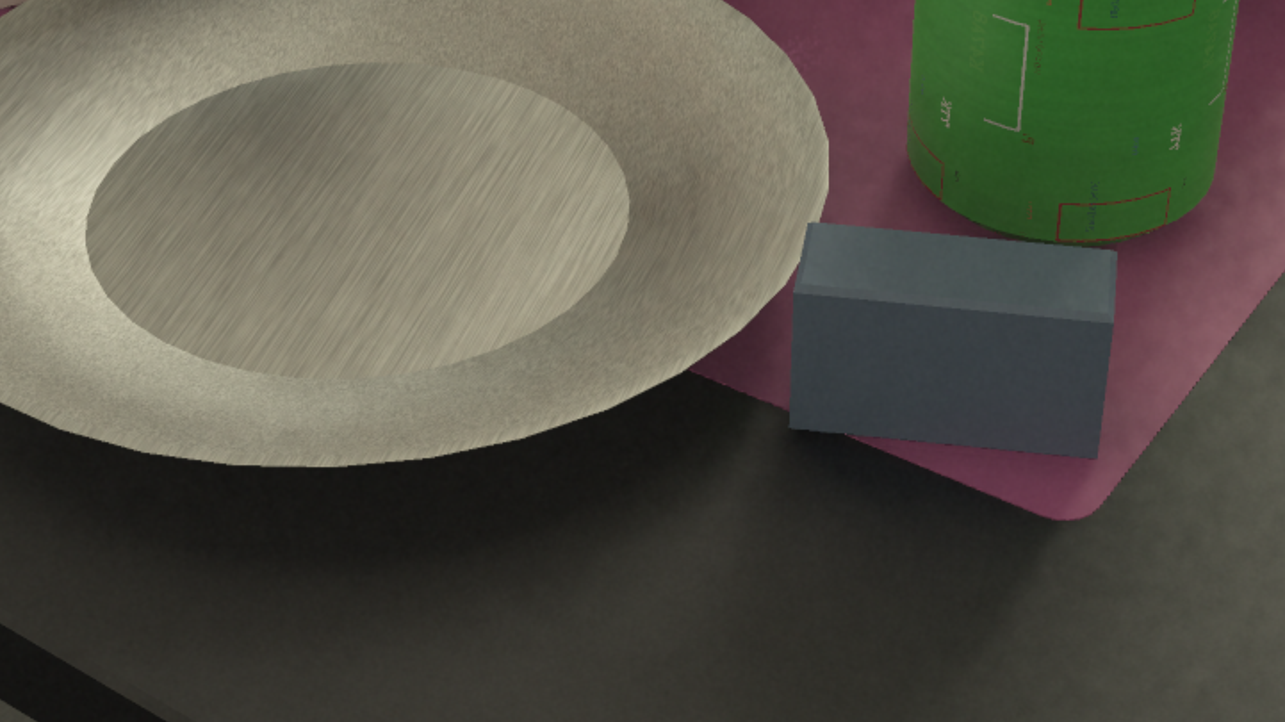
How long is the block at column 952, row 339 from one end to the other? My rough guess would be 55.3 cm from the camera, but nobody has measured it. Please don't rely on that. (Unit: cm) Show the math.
Distance from the camera ~ 59.2 cm
Endpoints: (794, 325), (1109, 355)
Apparent size = sqrt((1109 - 794)**2 + (355 - 325)**2) = 316 px
Focal length ~ 2730 px
True size = distance from the camera * apparent size / focal length = 59.2 * 316 / 2730 = 6.9 cm
